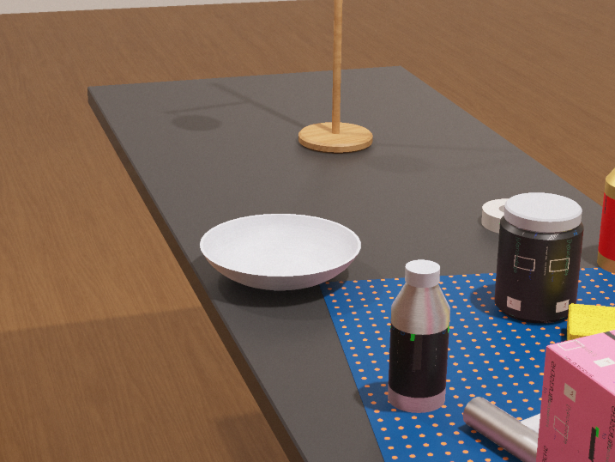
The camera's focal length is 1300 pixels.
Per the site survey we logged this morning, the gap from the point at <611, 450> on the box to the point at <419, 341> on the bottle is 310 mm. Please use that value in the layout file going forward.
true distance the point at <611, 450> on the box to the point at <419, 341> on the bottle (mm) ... 310
